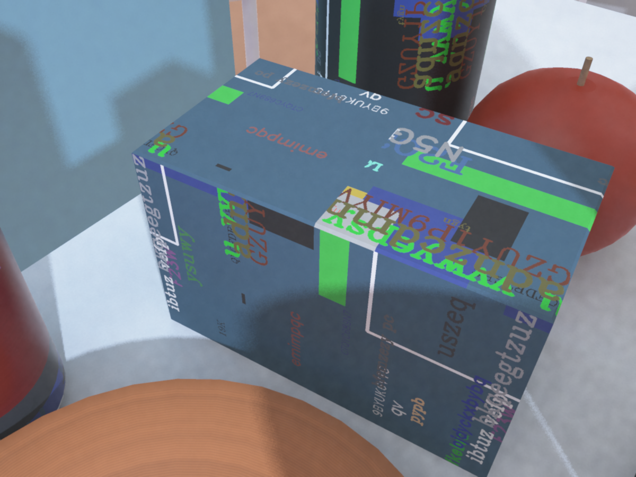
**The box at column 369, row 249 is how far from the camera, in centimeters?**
approx. 15 centimeters

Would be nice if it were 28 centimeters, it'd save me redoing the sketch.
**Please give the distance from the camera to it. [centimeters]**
approx. 15 centimeters

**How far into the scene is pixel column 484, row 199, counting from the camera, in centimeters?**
approx. 17 centimeters

